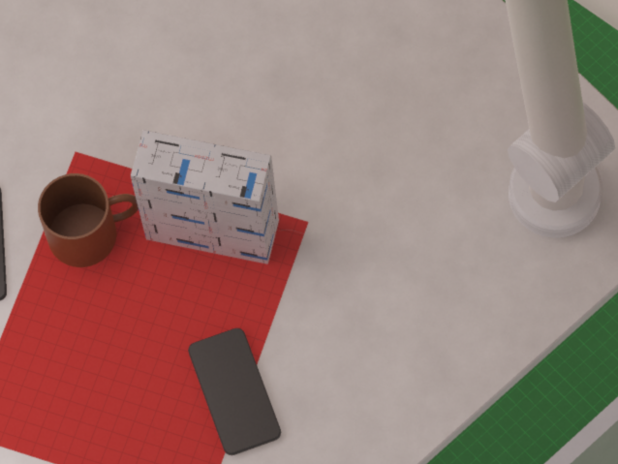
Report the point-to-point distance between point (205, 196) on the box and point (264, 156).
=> roughly 0.08m
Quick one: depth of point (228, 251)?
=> roughly 3.27m
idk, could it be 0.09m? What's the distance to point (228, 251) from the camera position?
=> roughly 3.27m
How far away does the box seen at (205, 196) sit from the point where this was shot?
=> roughly 3.11m
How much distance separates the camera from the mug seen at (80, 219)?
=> roughly 3.31m
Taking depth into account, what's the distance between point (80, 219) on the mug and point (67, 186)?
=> roughly 0.07m
